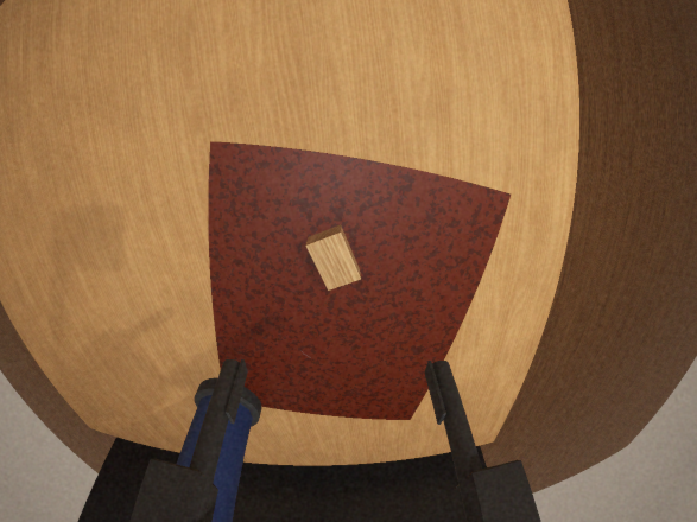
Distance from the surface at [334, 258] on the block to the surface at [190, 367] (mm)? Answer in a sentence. Between the surface at [334, 258] on the block and the surface at [190, 367], the distance is 243 mm.
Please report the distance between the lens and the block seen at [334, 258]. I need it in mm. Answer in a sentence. Relative to the camera, the block seen at [334, 258] sits at a depth of 233 mm.
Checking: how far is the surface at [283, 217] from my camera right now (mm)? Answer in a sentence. The surface at [283, 217] sits 234 mm from the camera.
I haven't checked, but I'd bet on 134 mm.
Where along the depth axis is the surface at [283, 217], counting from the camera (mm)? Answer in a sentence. The z-distance from the camera to the surface at [283, 217] is 234 mm.
